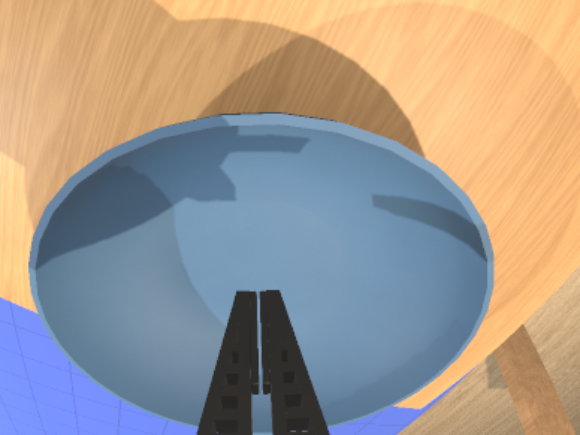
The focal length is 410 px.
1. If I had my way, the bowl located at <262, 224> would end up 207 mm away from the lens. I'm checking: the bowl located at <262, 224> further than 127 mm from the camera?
Yes
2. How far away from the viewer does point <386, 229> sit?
172 mm
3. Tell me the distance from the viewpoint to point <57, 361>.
248 mm
